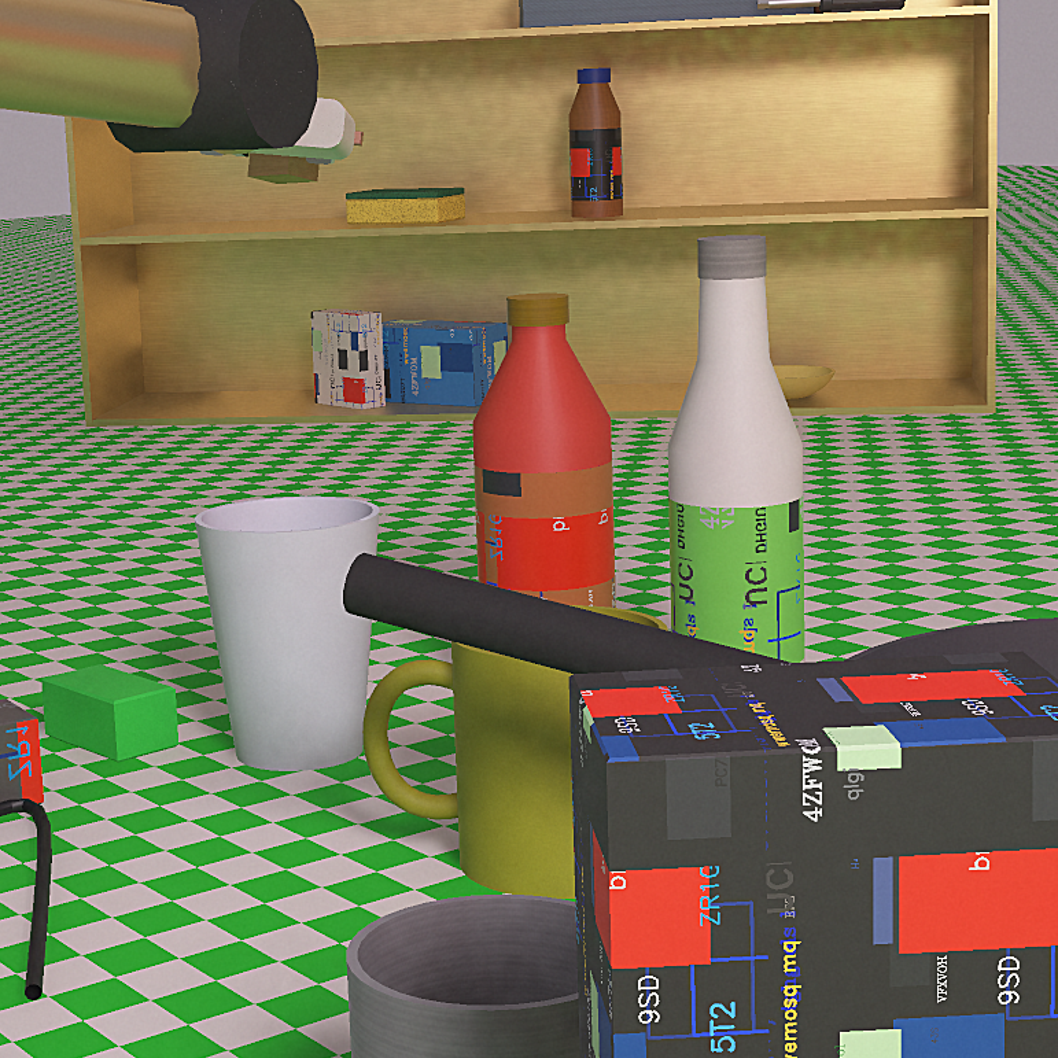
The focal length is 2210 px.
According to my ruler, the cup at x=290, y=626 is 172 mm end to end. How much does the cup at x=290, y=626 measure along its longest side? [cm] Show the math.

Actual size = 17.2 cm (from the question)
So the length is 17.2 cm.
